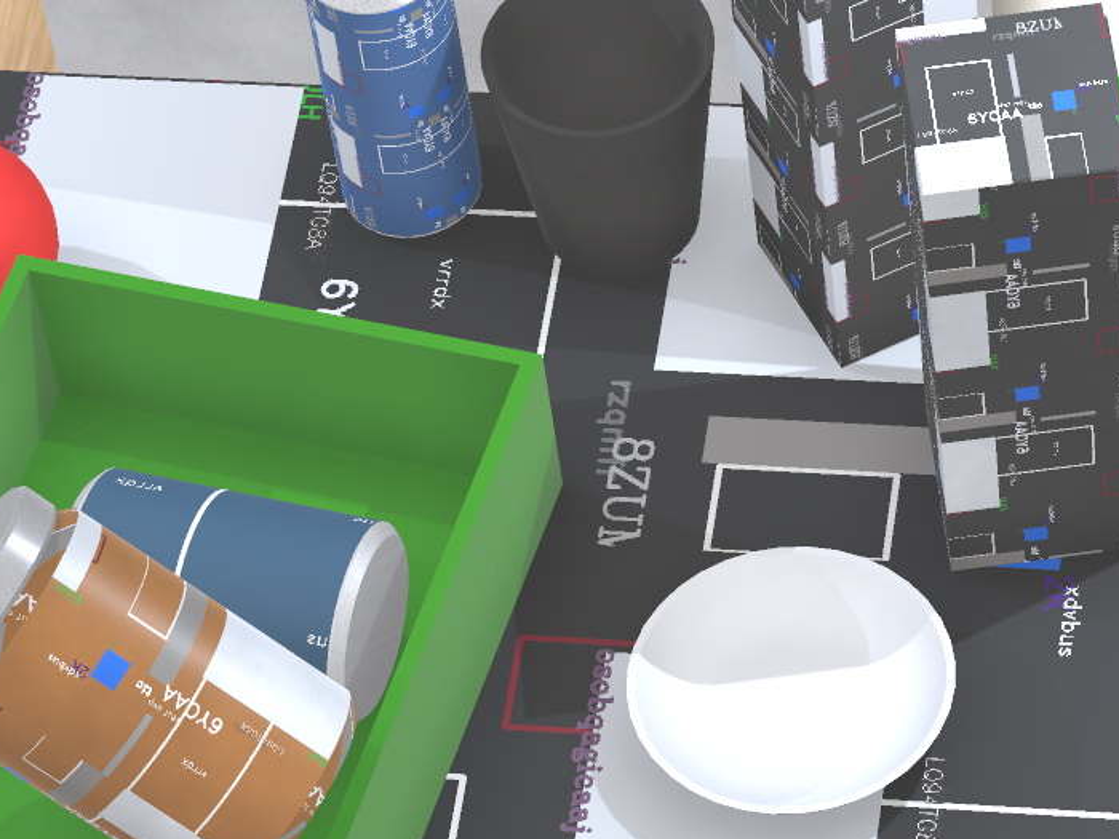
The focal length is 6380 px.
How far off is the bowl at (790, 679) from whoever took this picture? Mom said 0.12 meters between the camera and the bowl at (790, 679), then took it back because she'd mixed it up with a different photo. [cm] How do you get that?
Physical size: about 11.5 cm
Edges: (627, 680), (955, 680)
Size in pixels = 955 - 627 = 328 px
Distance = focal length * physical size / size in pixels = 6380 * 11.5 / 328 = 223.7 cm
